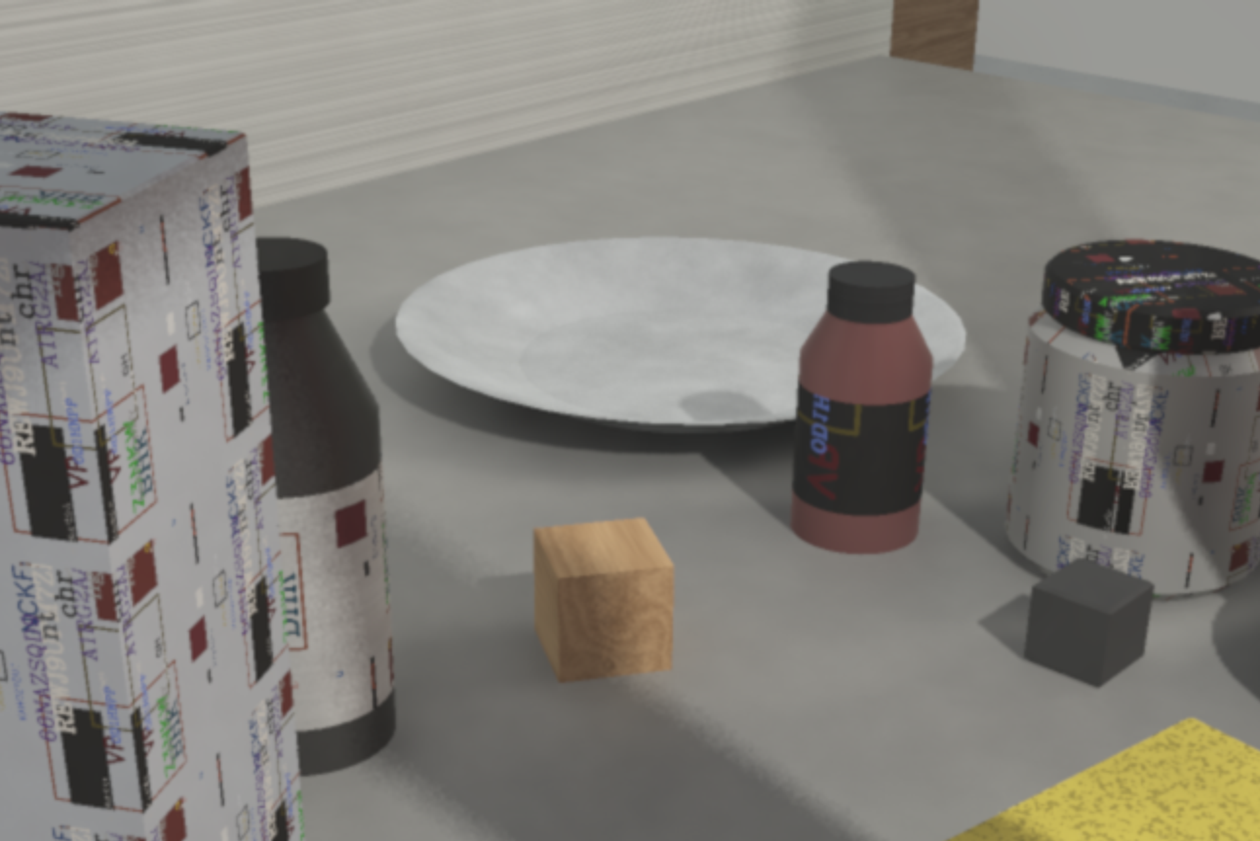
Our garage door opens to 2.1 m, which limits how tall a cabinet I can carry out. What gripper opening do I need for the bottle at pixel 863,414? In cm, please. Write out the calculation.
Distance from the camera ≈ 65.1 cm
Opposite edges: (796, 402), (928, 412)
Size in pixels = √((928 − 796)² + (412 − 402)²) = 132 px
Focal length ≈ 1870 px
Real size = distance from the camera × size in pixels / focal length = 65.1 × 132 / 1870 = 4.6 cm
